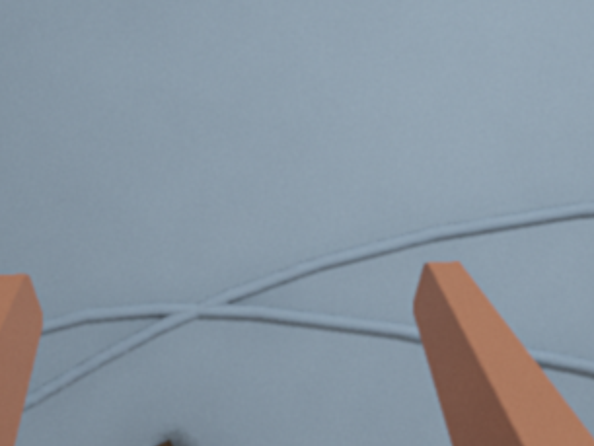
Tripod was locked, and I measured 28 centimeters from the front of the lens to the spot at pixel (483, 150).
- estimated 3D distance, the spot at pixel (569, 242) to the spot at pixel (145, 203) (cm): 20.3
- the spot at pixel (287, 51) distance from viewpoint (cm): 27.8
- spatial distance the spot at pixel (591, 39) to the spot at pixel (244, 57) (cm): 16.4
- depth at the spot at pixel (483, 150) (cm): 28
